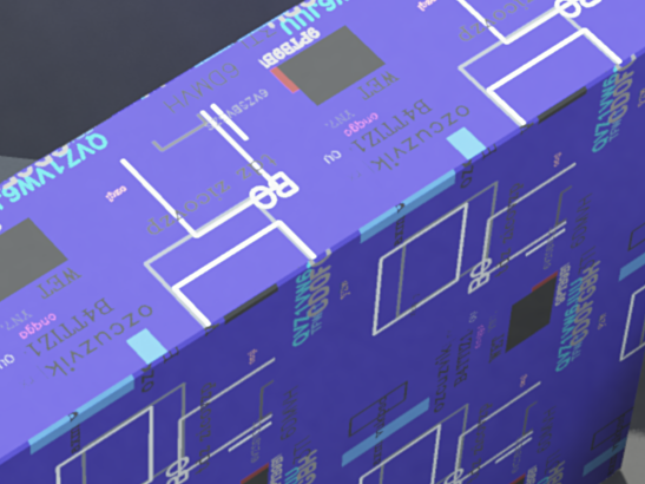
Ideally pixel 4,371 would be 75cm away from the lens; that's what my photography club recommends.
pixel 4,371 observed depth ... 72.9cm
